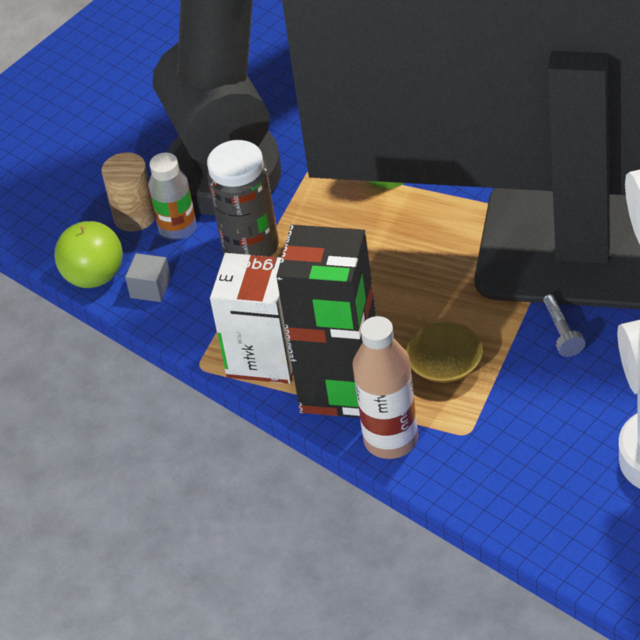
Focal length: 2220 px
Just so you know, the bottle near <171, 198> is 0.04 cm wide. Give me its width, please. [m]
It looks closer to 0.04 m, so I'd double-check that 0.04 cm.
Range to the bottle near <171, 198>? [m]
2.39 m
